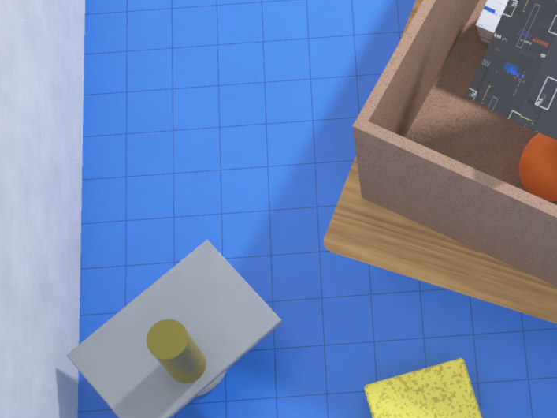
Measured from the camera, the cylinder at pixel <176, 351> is 99.3 cm away.
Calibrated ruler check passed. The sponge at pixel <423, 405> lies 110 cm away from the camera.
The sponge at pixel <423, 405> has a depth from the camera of 110 cm.
